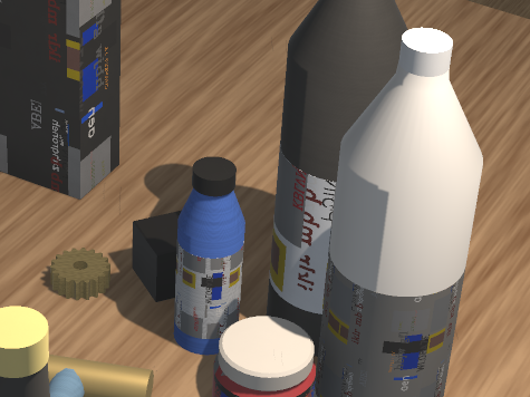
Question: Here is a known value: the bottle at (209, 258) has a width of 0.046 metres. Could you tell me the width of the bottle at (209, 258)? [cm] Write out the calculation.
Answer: Real size ≈ 4.6 cm (from the question)
So the width is 4.6 cm.
